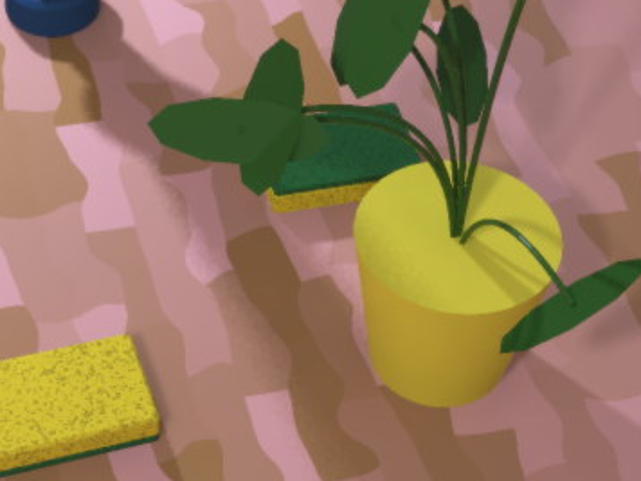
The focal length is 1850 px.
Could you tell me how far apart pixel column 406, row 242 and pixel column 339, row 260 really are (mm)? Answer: 150
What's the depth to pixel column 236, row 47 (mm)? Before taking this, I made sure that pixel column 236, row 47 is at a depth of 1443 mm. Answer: 1443
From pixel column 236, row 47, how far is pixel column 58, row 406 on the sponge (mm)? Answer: 389
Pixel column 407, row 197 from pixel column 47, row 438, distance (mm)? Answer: 273
